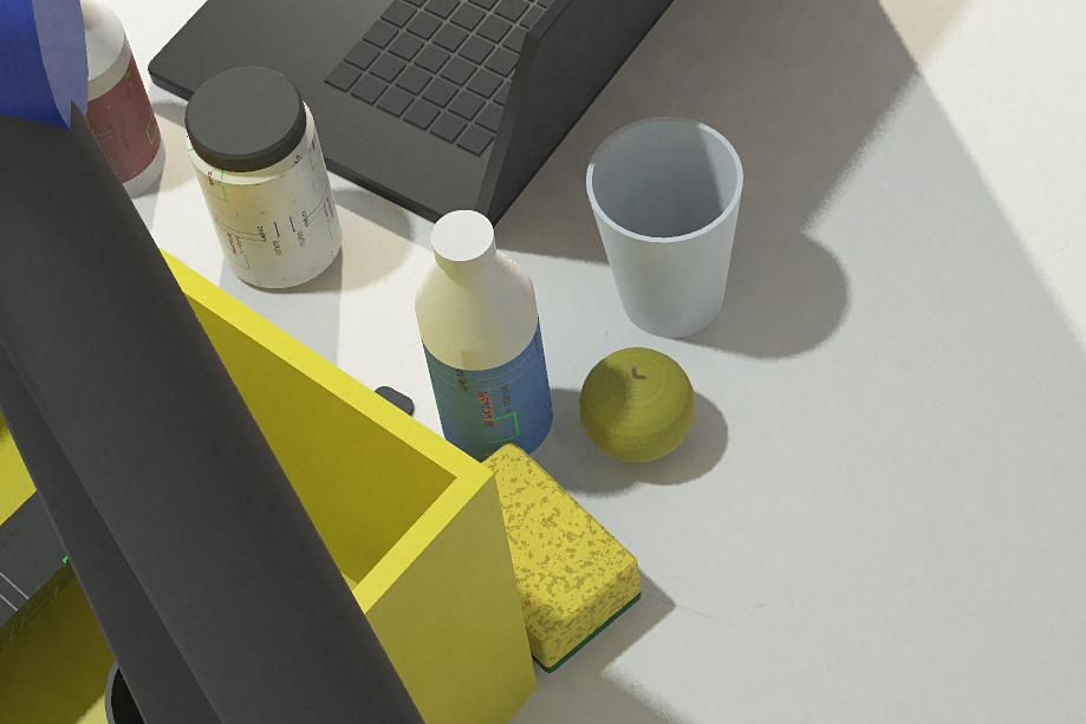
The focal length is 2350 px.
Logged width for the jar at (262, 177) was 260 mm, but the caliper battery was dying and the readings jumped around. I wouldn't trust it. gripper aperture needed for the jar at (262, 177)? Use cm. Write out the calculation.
Depth ~ 126.4 cm
Edges: (204, 196), (323, 157)
Apparent size = sqrt((323 - 204)**2 + (196 - 157)**2) = 125 px
Actual size = depth * apparent size / focal length = 126.4 * 125 / 2350 = 6.7 cm
